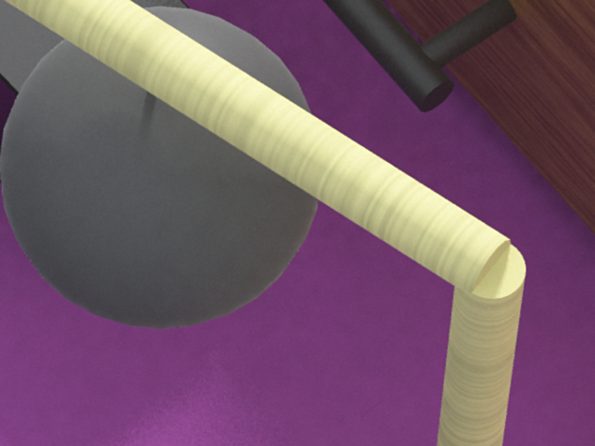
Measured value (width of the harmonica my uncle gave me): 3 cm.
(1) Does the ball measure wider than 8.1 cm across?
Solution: no
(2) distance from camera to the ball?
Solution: 112.8 cm
